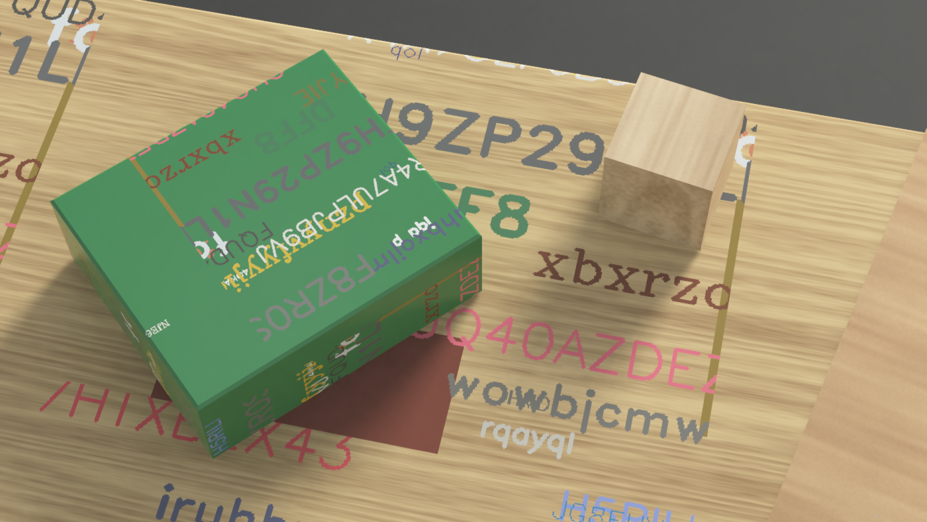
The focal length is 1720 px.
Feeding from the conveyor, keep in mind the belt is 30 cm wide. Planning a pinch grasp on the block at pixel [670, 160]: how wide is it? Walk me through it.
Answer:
Depth ≈ 43.9 cm
Edges: (611, 141), (727, 179)
Size in the image = sqrt((727 - 611)^2 + (179 - 141)^2) = 122 px
Actual size = depth * size in the image / focal length = 43.9 * 122 / 1720 = 3.1 cm
